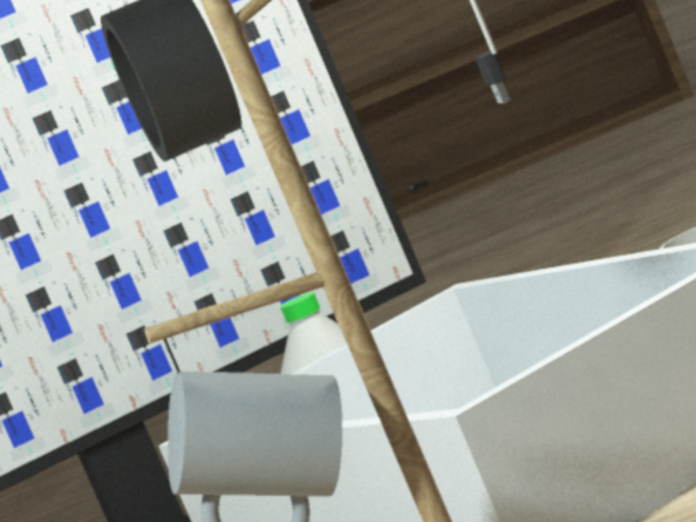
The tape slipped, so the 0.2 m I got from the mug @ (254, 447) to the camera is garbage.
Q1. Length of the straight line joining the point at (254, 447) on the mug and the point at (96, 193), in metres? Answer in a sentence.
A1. The segment joining the point at (254, 447) on the mug and the point at (96, 193) has a length of 0.8 m.

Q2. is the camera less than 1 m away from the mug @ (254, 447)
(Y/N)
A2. N

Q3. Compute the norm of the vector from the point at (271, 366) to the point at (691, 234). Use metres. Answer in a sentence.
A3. As the crow flies, the point at (271, 366) to the point at (691, 234) is 0.9 m.

